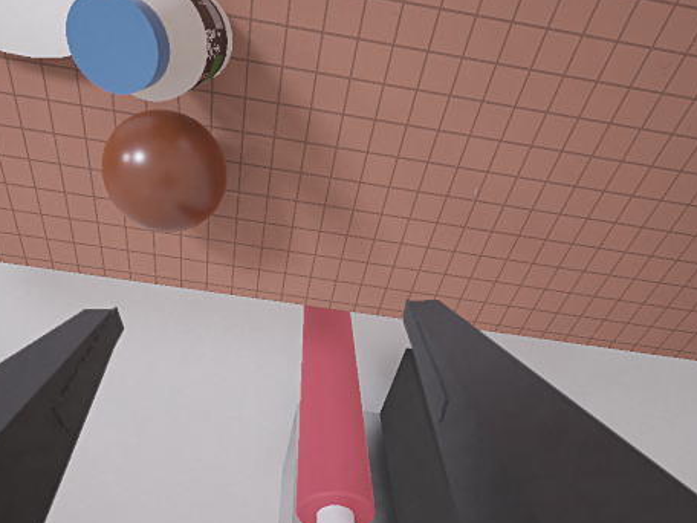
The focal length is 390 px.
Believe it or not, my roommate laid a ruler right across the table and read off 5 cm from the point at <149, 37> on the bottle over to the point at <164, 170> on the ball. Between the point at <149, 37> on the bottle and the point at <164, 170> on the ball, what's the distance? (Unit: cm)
5cm
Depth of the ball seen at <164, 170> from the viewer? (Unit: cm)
about 13.1cm
